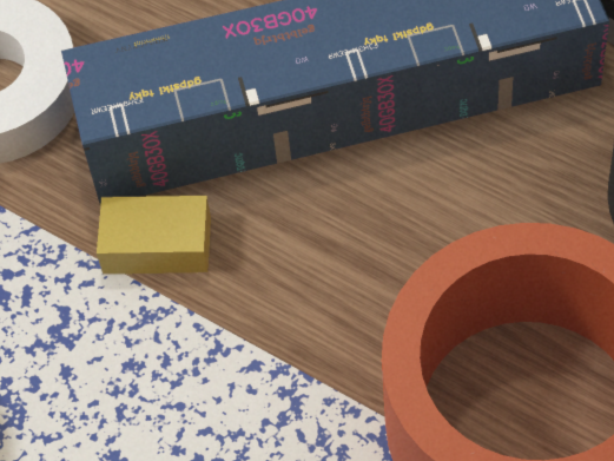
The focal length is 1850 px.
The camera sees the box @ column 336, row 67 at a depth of 675 mm.
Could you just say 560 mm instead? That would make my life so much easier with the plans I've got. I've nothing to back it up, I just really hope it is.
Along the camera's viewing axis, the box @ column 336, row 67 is 675 mm out.
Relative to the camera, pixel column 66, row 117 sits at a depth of 719 mm.
